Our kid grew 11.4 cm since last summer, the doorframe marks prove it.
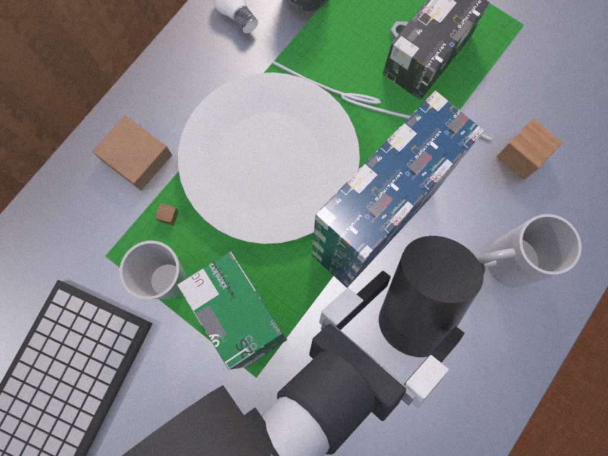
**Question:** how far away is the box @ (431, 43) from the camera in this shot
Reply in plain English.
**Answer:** Around 68.4 cm.

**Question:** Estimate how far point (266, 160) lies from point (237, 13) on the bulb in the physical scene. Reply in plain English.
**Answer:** The distance is about 20.7 cm.

